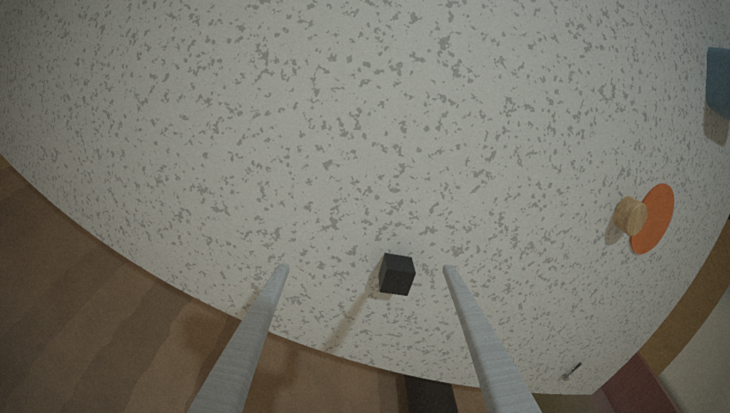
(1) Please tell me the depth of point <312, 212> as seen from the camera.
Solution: approximately 23.5 centimetres
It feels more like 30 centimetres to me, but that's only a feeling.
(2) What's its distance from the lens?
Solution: approximately 23.5 centimetres
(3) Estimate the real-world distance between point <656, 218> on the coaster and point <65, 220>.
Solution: approximately 105 centimetres
